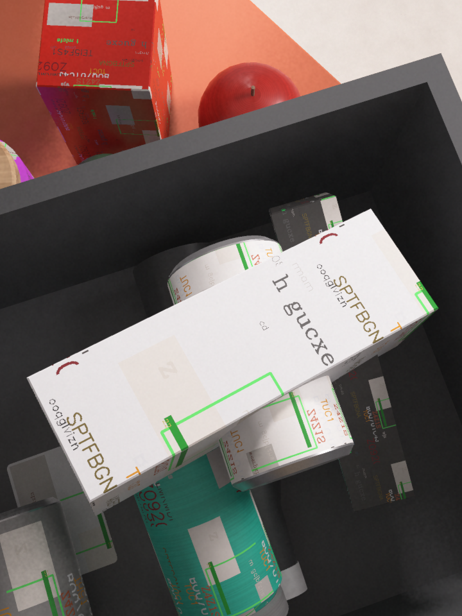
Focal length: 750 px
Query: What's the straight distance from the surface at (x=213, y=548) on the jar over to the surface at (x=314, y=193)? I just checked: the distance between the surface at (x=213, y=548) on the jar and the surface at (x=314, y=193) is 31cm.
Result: 31cm.
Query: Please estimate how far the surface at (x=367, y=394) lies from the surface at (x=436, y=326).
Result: 13.3cm.
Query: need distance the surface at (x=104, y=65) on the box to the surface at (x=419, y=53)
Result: 116.8cm.
